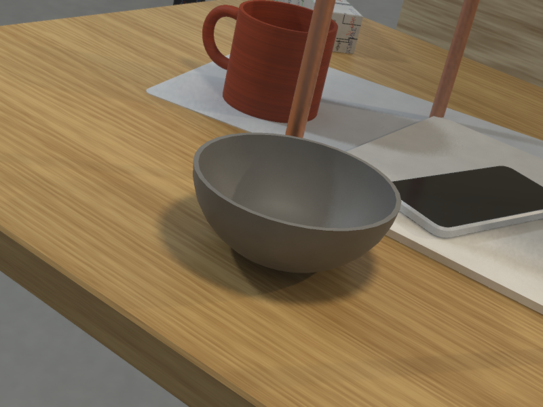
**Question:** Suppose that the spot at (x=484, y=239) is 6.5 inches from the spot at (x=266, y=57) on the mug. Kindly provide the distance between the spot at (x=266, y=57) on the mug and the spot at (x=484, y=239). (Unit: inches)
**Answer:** 6.5 inches.

